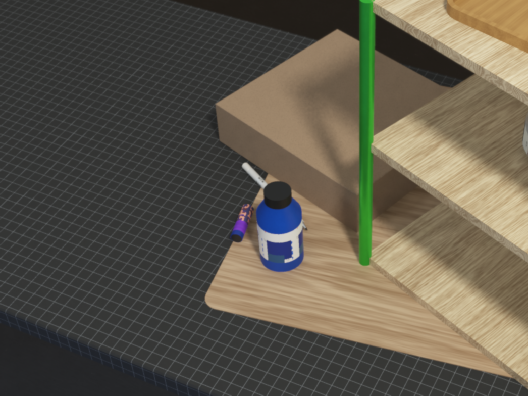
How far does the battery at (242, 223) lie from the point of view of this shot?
1.212 m.
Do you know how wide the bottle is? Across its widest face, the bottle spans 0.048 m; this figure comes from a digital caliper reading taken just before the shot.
0.048 m.
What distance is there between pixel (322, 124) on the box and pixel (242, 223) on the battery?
0.158 m.
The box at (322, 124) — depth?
1.271 m.
